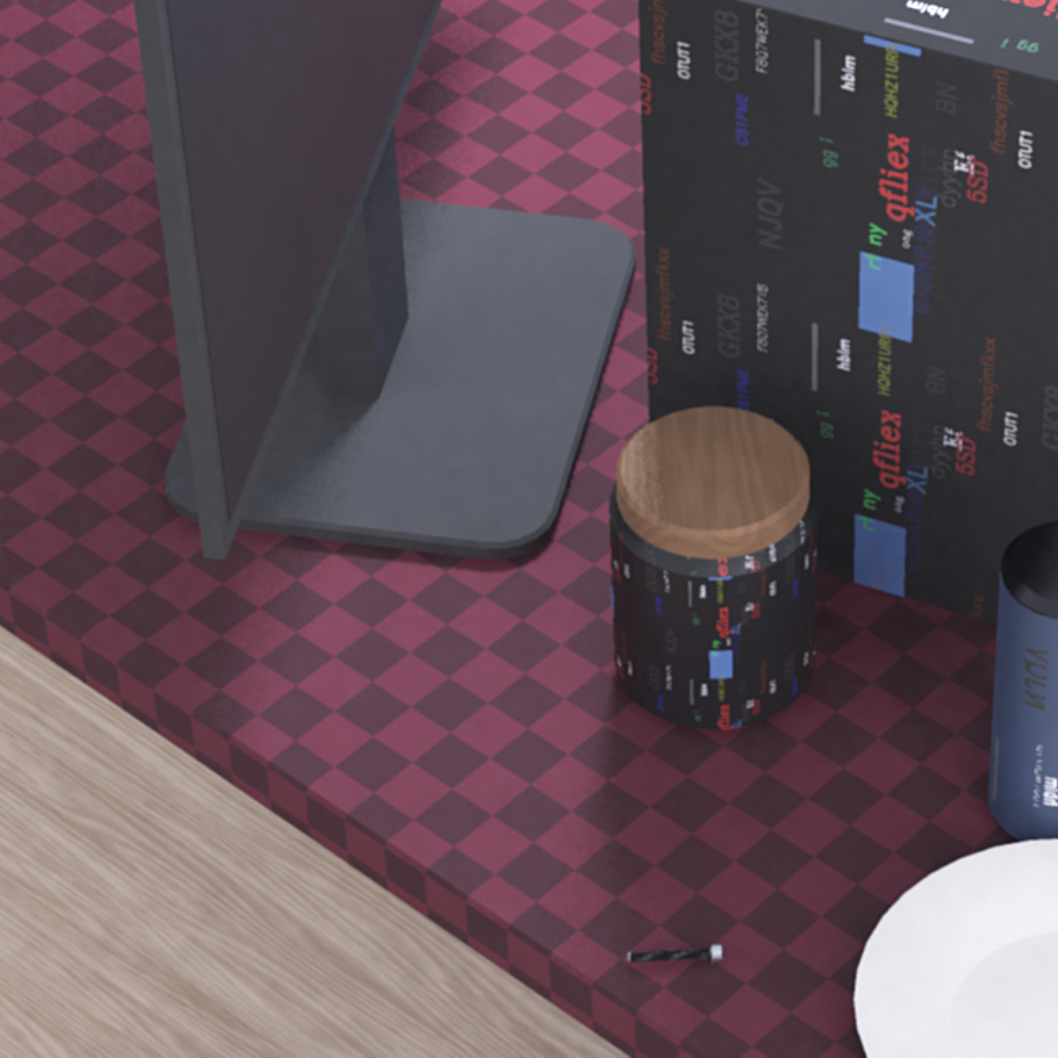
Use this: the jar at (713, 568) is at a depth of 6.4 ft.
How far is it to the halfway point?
3.2 ft
